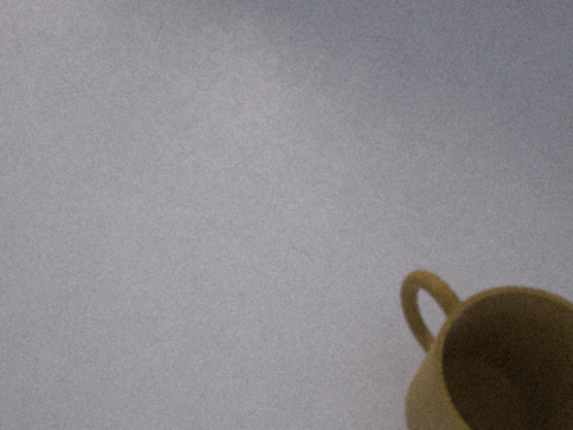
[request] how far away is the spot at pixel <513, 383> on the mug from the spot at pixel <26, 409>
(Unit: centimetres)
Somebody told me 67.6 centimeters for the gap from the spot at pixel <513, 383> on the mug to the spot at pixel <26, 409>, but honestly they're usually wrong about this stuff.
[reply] around 32 centimeters
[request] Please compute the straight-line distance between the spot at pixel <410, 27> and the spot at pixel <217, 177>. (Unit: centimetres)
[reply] around 25 centimeters
